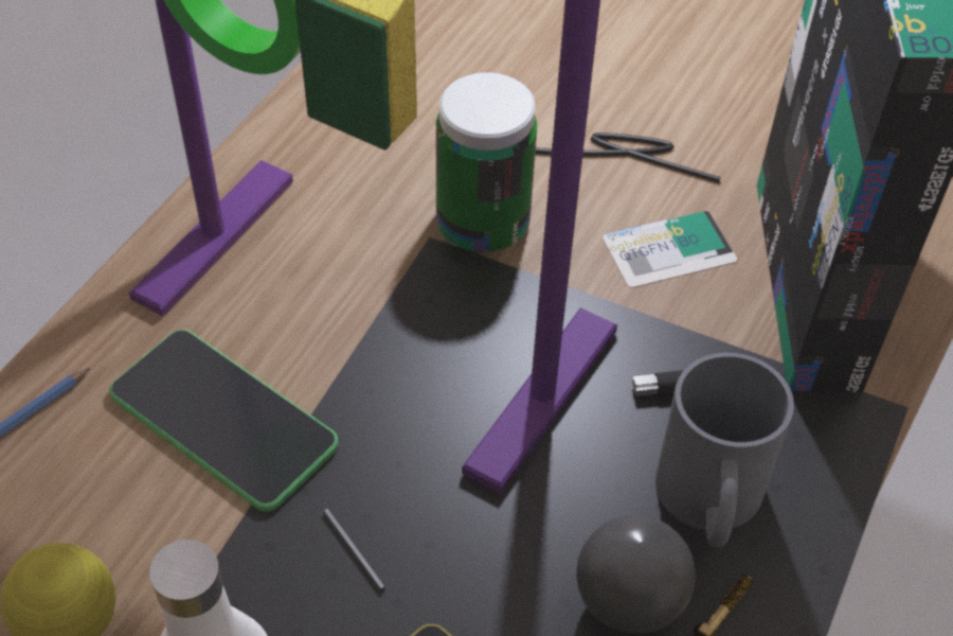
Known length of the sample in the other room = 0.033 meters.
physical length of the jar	0.128 meters.
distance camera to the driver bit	0.871 meters.
